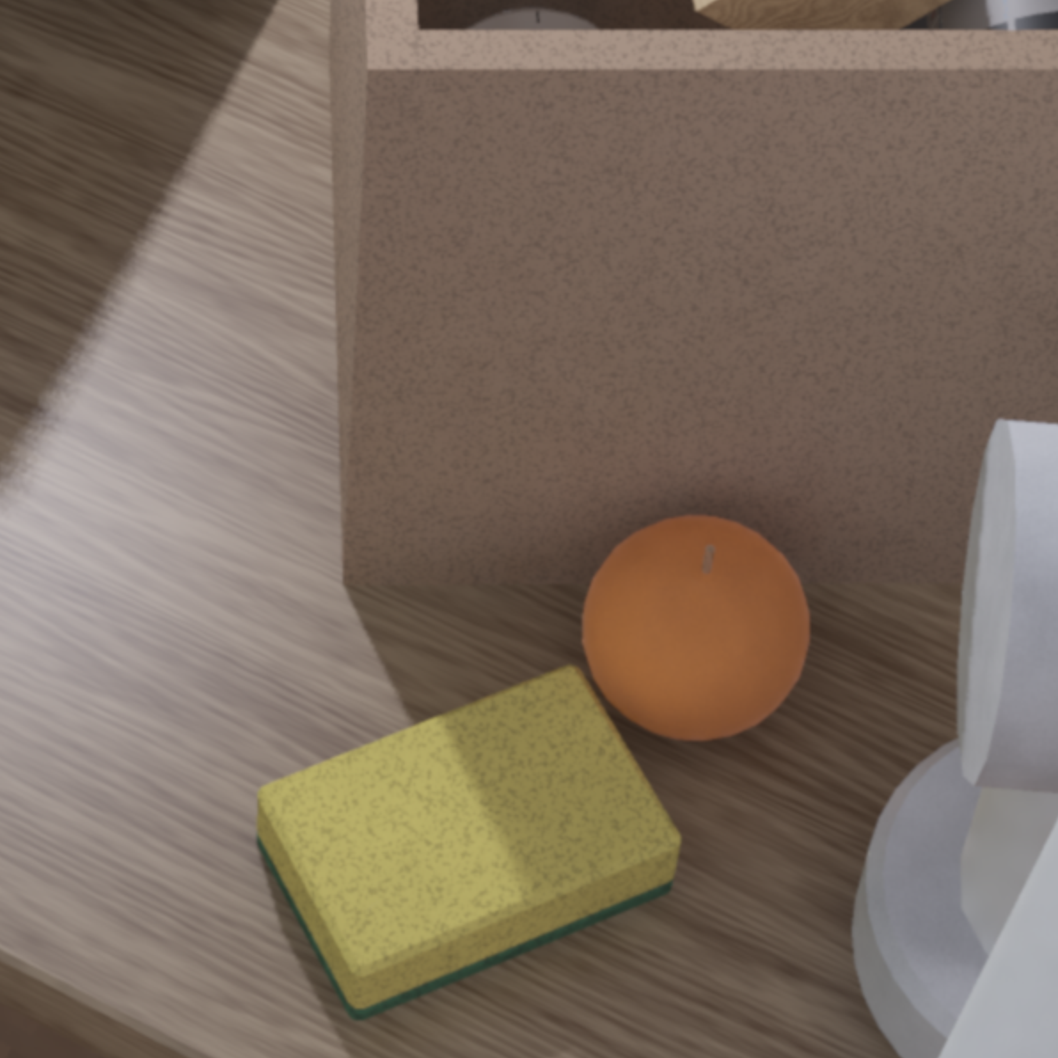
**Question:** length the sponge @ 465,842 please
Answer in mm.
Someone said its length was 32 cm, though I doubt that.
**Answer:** 100

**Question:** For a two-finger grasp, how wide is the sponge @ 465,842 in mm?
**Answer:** 67

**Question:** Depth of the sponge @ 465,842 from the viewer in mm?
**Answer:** 1057

